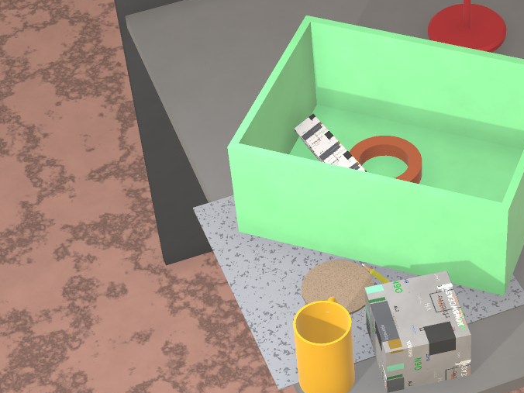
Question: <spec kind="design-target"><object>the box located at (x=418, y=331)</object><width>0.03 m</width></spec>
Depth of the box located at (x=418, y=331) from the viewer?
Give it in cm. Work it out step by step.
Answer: Actual size ≈ 12.9 cm
Edge pixels: (371, 341), (465, 320)
Size in the image = √((465 − 371)² + (341 − 320)²) = 96 px
Focal length ≈ 1550 px
Depth = focal length × actual size / size in the image = 1550 × 12.9 / 96 = 208.3 cm
